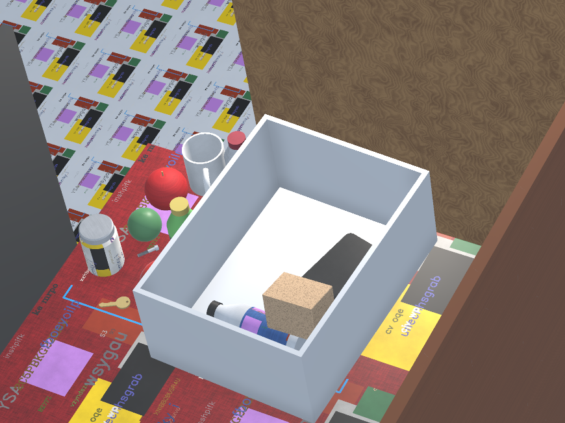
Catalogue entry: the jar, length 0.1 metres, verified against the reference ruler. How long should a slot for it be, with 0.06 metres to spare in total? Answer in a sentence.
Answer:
That comes to 0.16 metres.
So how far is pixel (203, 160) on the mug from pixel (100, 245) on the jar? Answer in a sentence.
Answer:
Pixel (203, 160) on the mug and pixel (100, 245) on the jar are 0.26 metres apart.
